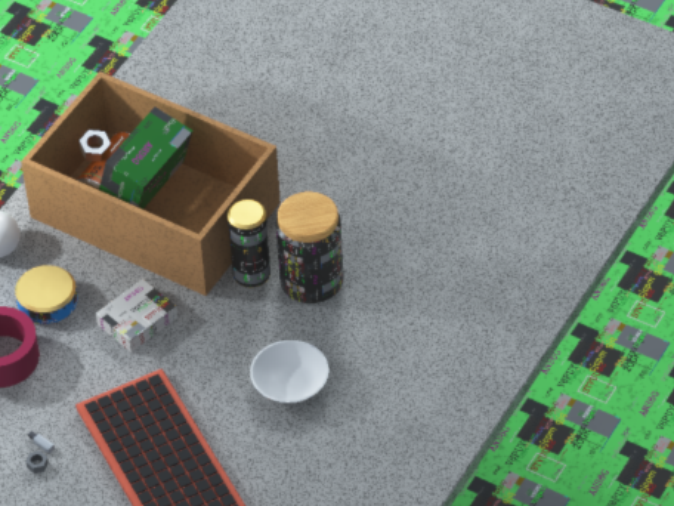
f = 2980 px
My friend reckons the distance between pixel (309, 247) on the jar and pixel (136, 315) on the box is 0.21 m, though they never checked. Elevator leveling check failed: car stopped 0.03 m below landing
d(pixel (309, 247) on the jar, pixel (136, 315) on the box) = 0.26 m
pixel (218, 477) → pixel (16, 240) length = 0.5 m
